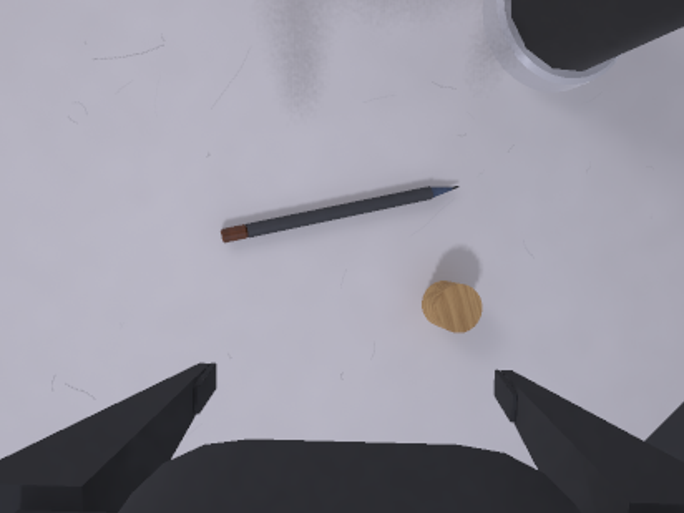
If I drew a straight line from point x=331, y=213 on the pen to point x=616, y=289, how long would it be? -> Between point x=331, y=213 on the pen and point x=616, y=289, the distance is 0.194 m.
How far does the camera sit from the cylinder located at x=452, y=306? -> The distance between the lens and the cylinder located at x=452, y=306 is 0.298 m.
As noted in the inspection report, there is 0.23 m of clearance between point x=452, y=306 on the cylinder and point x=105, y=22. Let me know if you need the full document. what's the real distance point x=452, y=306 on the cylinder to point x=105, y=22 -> Taking depth into account, point x=452, y=306 on the cylinder and point x=105, y=22 are 0.23 m apart.
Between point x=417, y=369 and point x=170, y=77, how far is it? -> In the real scene, point x=170, y=77 and point x=417, y=369 are separated by 0.208 m, point to point.
